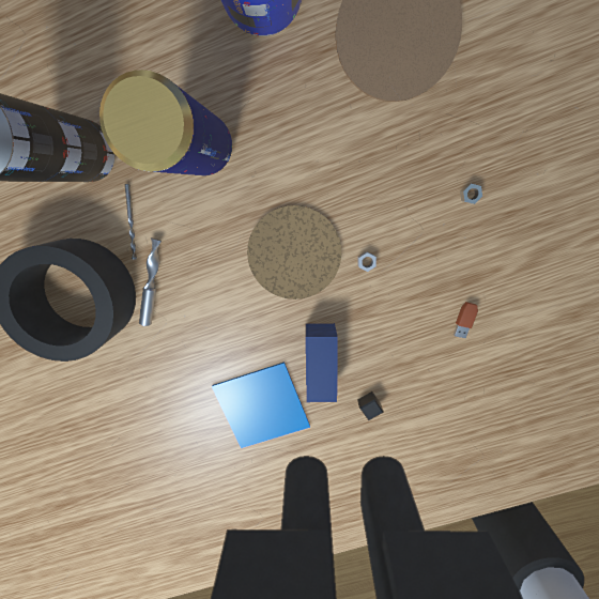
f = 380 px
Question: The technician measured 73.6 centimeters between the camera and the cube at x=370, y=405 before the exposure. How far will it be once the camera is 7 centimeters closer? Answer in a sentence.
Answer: That would be 66.6 centimeters.

